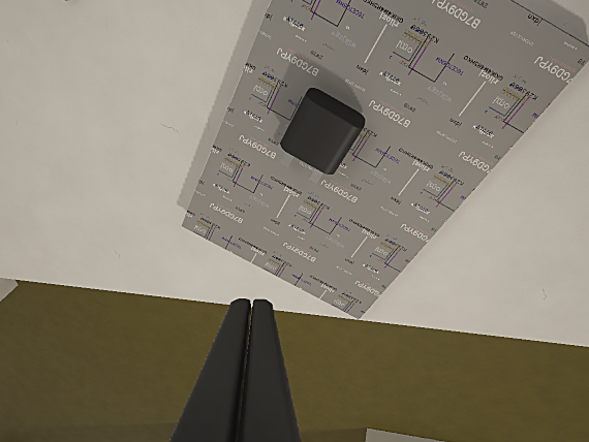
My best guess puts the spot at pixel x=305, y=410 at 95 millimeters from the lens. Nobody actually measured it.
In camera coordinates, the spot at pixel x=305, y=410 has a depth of 1883 millimeters.
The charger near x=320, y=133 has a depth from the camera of 277 millimeters.
